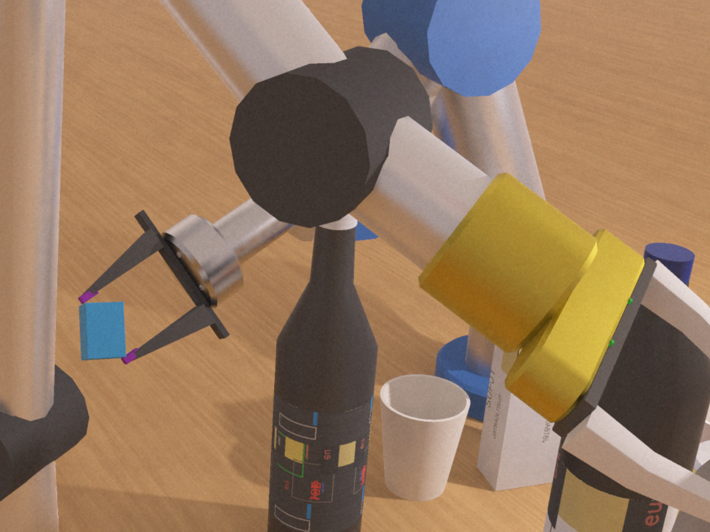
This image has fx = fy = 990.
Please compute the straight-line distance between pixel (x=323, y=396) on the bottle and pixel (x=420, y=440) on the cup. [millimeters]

around 159mm

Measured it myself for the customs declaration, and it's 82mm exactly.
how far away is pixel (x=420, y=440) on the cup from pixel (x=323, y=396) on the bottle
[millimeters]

82mm

